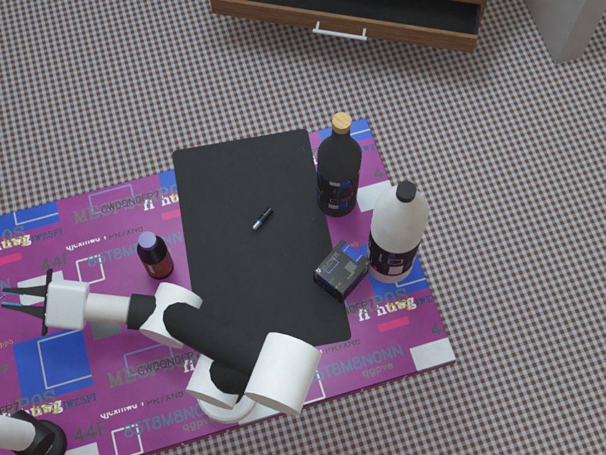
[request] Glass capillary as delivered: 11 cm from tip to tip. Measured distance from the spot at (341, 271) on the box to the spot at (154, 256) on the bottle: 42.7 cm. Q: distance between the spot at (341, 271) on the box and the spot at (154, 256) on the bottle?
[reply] 42.7 cm
